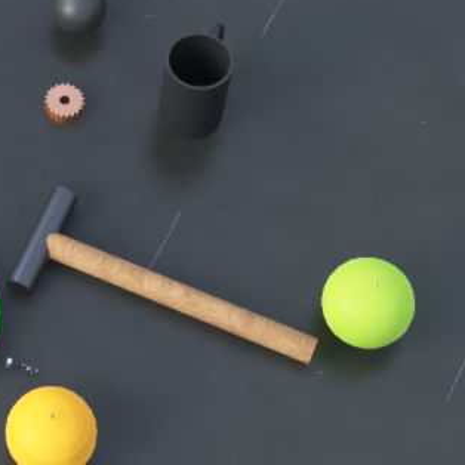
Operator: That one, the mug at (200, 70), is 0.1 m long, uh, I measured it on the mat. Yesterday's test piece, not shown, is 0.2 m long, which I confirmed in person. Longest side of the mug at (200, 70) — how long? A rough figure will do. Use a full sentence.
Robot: The true length of the mug at (200, 70), not its pixel size, is 0.1 m.
